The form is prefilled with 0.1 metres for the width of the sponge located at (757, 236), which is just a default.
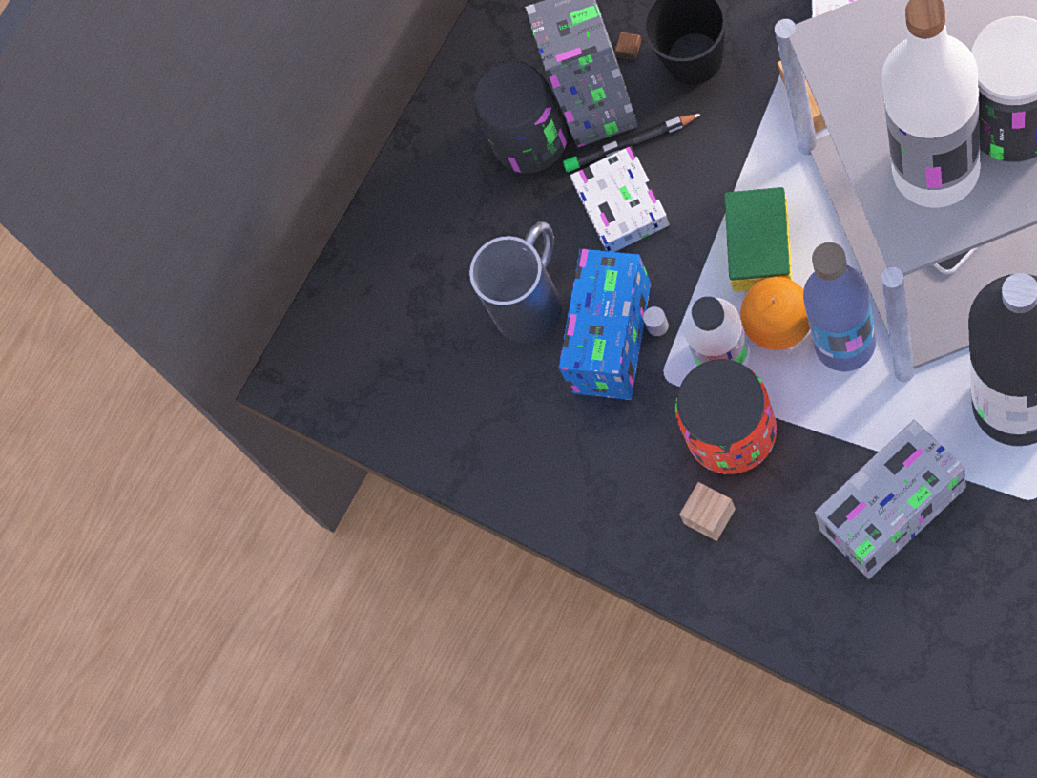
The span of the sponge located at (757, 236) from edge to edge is 0.06 metres.
